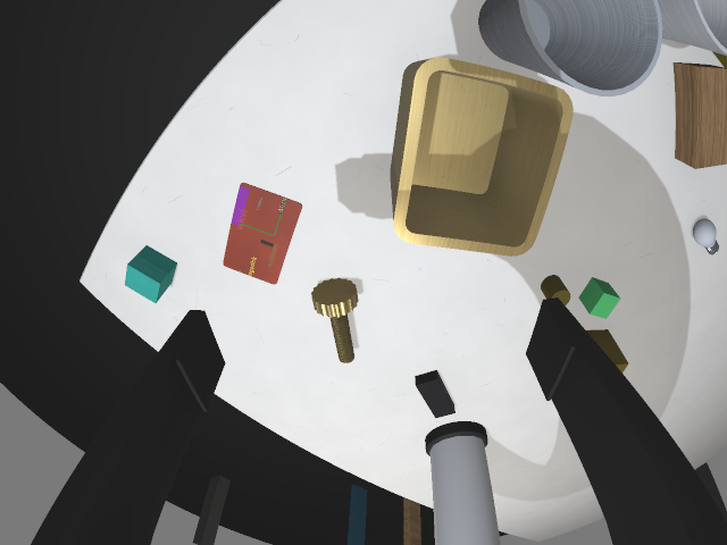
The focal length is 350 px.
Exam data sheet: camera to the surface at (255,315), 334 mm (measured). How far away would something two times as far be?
It works out to 668 mm.
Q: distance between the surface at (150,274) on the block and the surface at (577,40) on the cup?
I get 377 mm.
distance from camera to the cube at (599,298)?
273 mm.
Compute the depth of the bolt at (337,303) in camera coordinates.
That's 273 mm.
